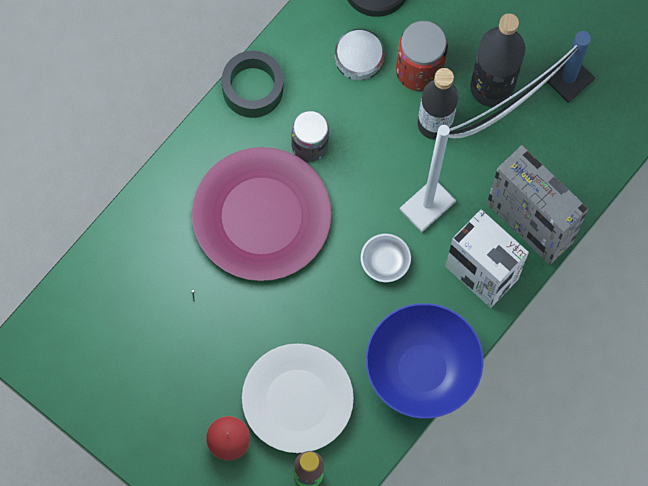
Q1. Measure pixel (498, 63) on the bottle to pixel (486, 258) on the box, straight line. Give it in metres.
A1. 0.33

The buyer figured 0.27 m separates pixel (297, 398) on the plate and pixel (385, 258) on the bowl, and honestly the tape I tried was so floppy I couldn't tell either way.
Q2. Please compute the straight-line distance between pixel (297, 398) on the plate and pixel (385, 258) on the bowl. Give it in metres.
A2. 0.28

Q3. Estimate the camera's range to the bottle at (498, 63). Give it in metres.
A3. 3.72

